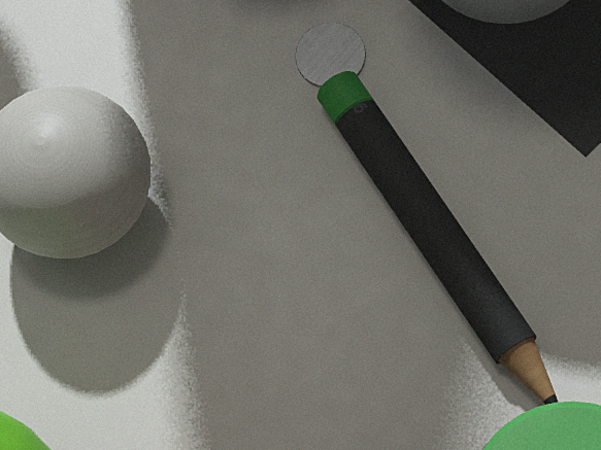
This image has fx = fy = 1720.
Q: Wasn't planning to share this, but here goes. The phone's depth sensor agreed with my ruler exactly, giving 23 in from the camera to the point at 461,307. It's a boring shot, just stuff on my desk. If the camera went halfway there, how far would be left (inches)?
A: 11.5 in.
